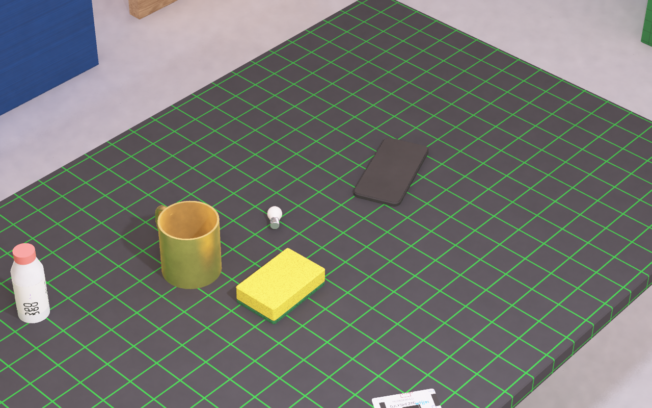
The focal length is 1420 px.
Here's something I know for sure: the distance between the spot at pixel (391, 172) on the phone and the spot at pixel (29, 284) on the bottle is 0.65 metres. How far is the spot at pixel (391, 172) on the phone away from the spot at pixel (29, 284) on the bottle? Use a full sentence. As the crow flies, the spot at pixel (391, 172) on the phone to the spot at pixel (29, 284) on the bottle is 0.65 metres.
